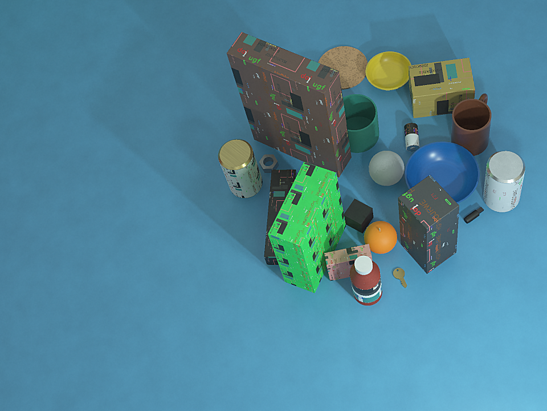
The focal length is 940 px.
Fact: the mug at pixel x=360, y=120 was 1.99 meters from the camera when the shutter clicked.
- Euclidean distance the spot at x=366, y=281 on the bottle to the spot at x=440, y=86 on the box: 0.46 meters
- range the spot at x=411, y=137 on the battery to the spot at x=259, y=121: 0.31 meters
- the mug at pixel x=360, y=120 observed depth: 1.99 meters
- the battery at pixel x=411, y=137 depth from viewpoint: 1.93 meters
